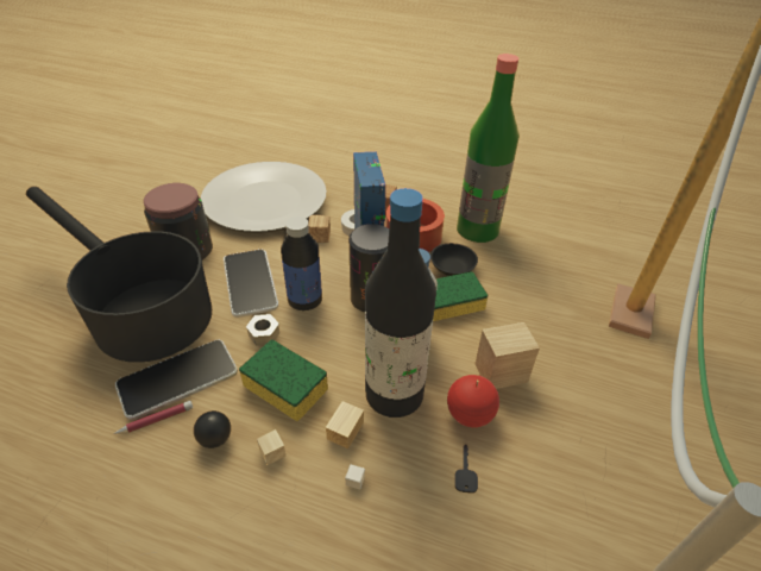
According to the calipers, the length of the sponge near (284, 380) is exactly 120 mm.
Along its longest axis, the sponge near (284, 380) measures 120 mm.
